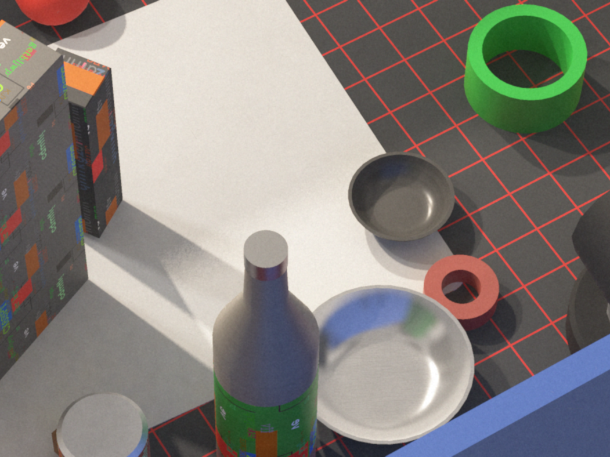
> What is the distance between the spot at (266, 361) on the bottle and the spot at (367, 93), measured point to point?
0.44m.
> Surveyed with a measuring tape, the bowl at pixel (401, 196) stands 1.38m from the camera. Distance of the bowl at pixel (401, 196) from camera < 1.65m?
Yep.
